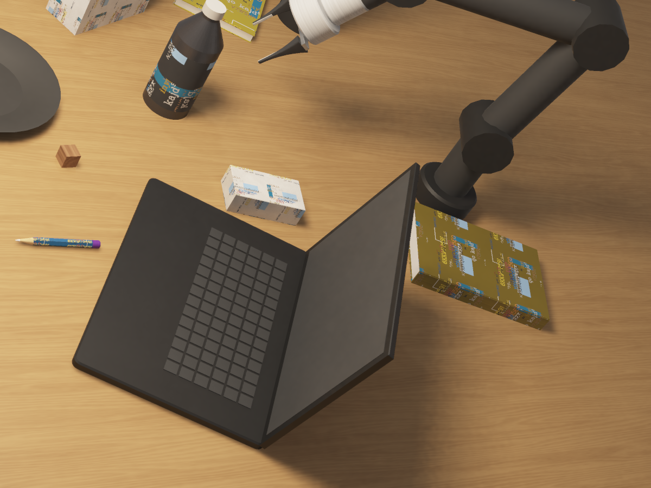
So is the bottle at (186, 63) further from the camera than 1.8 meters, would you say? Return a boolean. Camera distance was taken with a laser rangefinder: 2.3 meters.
True
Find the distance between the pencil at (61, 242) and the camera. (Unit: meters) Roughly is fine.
Roughly 2 meters.
